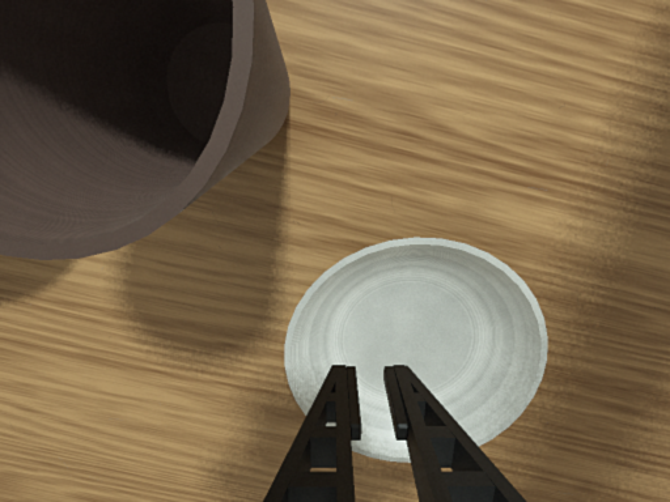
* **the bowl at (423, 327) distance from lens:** 0.189 metres.
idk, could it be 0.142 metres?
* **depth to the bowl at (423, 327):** 0.189 metres.
